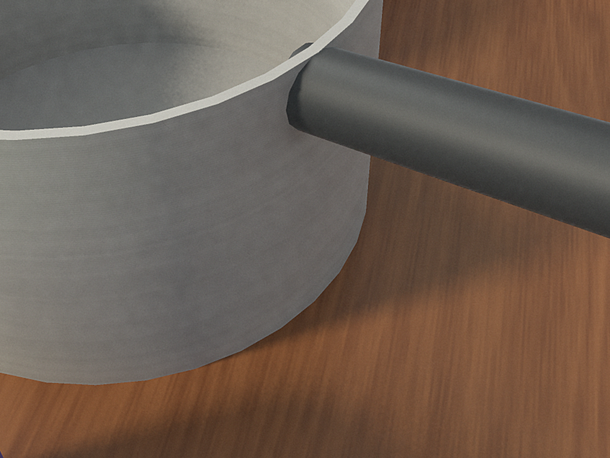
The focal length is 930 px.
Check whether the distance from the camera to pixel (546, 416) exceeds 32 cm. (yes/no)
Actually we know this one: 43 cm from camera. yes
